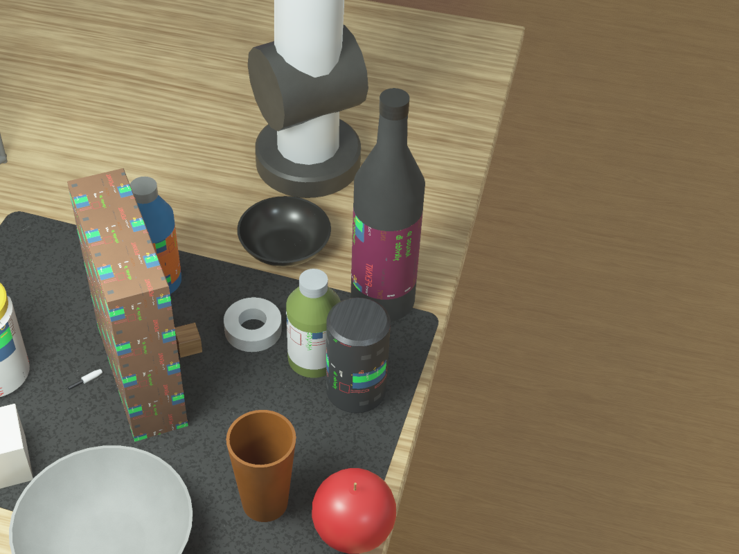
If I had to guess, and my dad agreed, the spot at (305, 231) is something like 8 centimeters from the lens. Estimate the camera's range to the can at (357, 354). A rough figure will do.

~122 centimeters

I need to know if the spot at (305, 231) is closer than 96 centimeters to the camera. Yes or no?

no

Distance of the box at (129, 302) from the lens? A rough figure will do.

~111 centimeters

